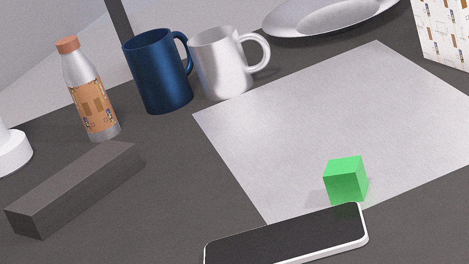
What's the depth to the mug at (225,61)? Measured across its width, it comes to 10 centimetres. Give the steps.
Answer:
Physical span = 10.0 cm (as stated)
Endpoints: (197, 71), (269, 45)
Span in the image = sqrt((269 - 197)^2 + (71 - 45)^2) = 77 px
Focal length ≈ 950 px
Depth = focal length * physical span / span in the image = 950 * 10.0 / 77 = 123.4 cm
